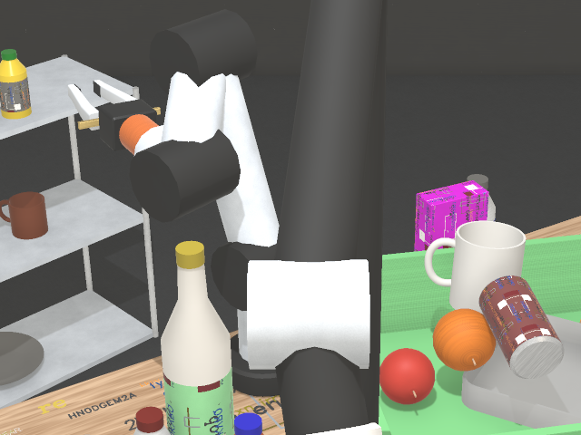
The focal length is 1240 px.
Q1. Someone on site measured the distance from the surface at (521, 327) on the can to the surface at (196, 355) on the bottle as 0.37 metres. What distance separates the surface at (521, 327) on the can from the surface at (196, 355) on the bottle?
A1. 0.37 metres

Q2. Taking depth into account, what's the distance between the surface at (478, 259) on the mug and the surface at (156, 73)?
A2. 0.44 metres

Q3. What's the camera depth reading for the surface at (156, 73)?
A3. 1.41 metres

